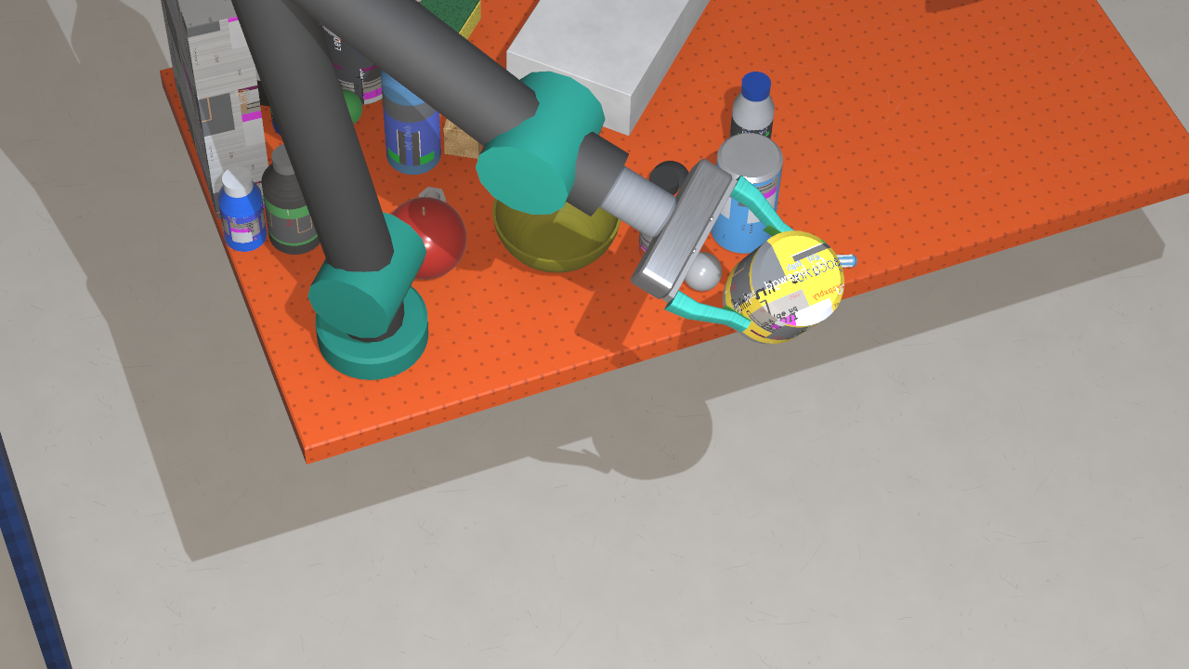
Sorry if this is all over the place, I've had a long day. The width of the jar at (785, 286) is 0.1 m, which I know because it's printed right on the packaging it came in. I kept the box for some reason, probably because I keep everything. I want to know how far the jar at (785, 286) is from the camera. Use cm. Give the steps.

Actual size = 10.0 cm (from the question)
Opposite edges: (741, 313), (835, 254)
Size in pixels = √((835 - 741)² + (313 - 254)²) = 111 px
Focal length ≈ 2460 px
Distance = focal length · actual size / size in pixels = 2460 · 10.0 / 111 = 221.6 cm
